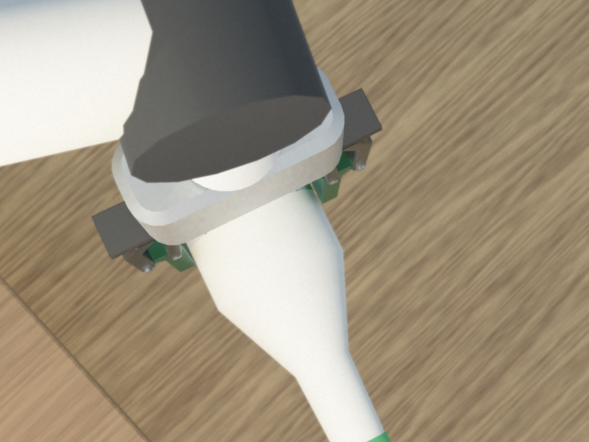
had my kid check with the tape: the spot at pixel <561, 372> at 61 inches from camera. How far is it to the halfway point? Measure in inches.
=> 30.5 inches
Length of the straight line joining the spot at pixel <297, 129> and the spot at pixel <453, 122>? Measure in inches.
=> 52 inches
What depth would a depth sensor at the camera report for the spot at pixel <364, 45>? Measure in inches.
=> 64.7 inches
